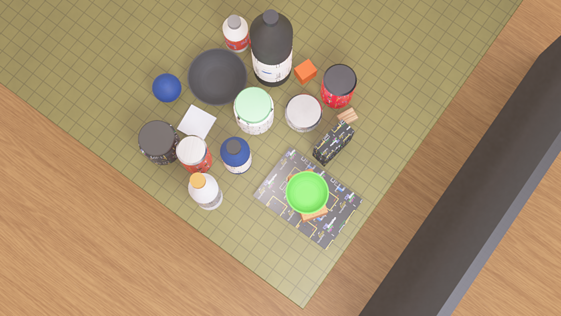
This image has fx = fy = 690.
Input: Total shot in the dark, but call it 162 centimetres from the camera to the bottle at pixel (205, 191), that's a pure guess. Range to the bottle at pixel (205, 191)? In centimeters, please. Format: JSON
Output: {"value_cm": 138}
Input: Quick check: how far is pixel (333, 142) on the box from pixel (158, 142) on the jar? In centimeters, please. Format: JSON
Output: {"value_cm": 37}
